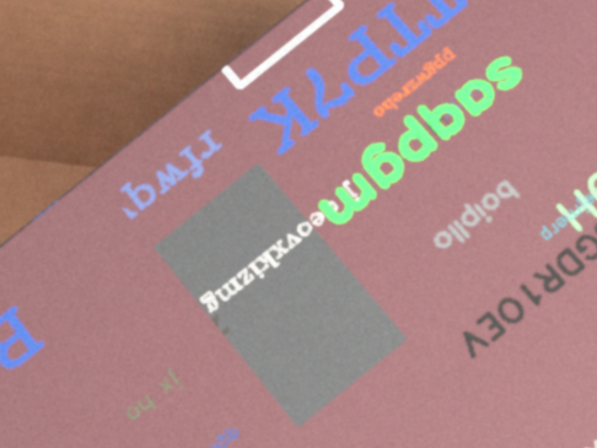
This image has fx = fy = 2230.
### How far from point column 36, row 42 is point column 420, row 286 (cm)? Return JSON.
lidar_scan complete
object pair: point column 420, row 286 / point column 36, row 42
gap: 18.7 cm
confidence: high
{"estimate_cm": 18.7}

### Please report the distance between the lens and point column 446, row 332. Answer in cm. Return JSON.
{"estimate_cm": 18.8}

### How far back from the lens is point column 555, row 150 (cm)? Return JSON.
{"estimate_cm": 19.2}

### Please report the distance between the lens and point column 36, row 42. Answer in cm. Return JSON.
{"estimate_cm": 36.7}

